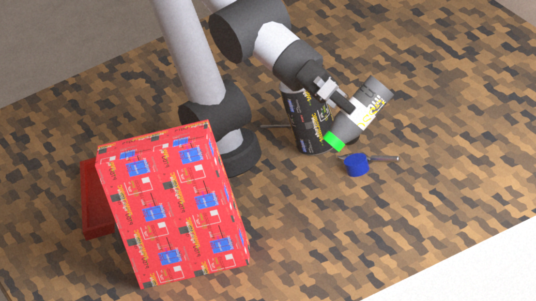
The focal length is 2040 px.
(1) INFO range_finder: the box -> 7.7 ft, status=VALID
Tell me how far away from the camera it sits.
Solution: The range from the camera to the box is 7.7 ft.
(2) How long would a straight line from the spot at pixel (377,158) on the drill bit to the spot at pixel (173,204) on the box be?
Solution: The segment joining the spot at pixel (377,158) on the drill bit and the spot at pixel (173,204) on the box has a length of 1 ft.
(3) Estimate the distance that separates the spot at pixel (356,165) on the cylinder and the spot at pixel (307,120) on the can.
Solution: The direct distance between the spot at pixel (356,165) on the cylinder and the spot at pixel (307,120) on the can works out to 0.3 ft.
